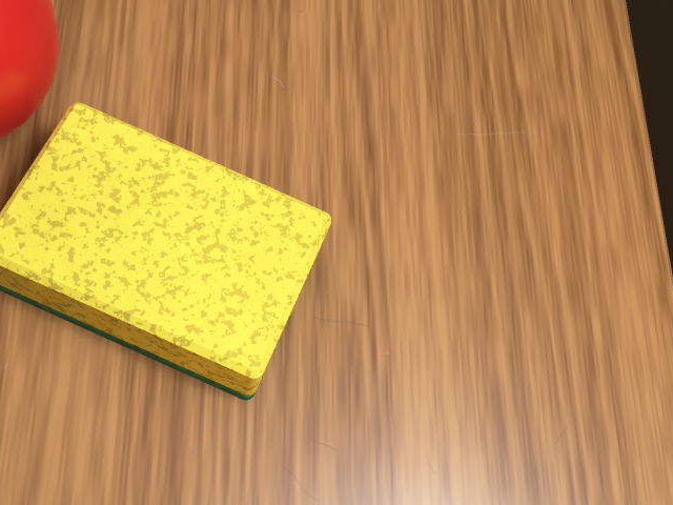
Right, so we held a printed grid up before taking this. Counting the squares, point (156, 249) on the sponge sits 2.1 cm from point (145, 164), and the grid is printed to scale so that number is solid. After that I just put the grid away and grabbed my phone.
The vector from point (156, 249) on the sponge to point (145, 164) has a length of 2.1 cm.
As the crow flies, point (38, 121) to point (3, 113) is 2.9 cm.
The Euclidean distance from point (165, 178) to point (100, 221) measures 1.8 cm.
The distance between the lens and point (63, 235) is 18.1 cm.
